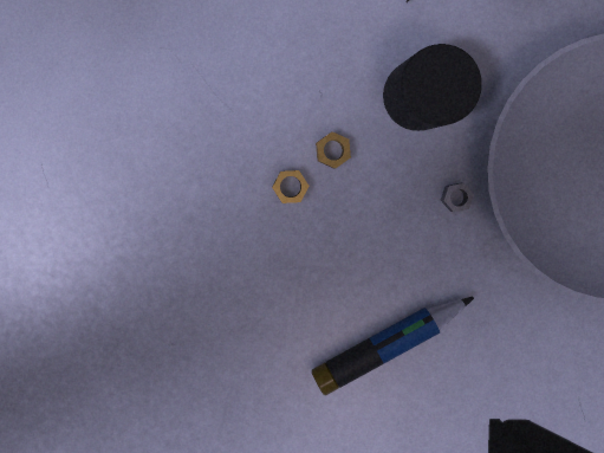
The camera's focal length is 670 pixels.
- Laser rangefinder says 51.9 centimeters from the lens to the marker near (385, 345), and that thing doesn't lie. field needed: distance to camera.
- Depth: 51.9 centimeters.
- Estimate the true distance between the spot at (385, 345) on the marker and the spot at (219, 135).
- It comes to 20.7 centimeters.
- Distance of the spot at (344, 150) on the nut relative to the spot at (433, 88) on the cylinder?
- 8.5 centimeters
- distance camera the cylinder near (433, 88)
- It's 46.2 centimeters away.
